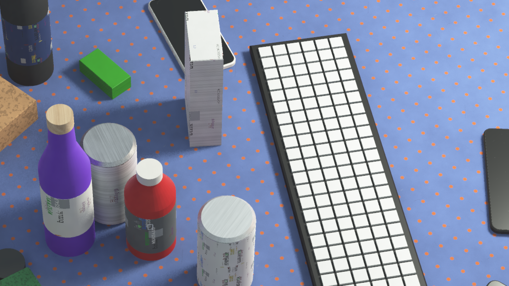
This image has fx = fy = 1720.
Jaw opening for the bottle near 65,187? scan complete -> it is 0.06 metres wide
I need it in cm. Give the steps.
Physical size = 6.0 cm (given)
No estimate is needed, so the answer is 6.0 cm.
